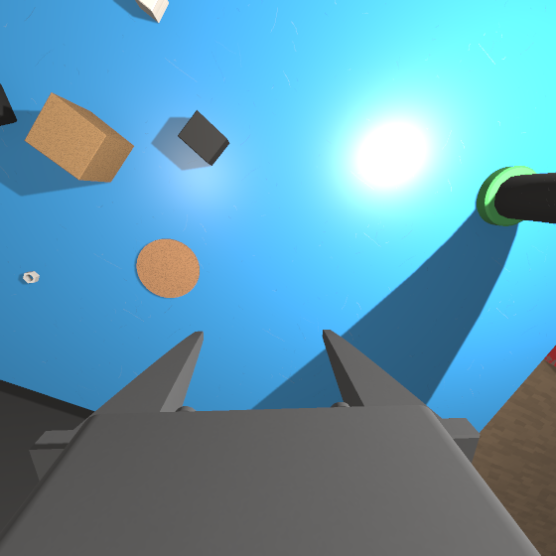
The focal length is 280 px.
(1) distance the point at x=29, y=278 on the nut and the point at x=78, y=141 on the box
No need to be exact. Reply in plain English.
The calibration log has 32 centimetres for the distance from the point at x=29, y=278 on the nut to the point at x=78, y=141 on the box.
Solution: Based on your figure, 32 centimetres.
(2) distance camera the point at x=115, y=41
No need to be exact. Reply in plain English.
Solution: That's 45 centimetres.
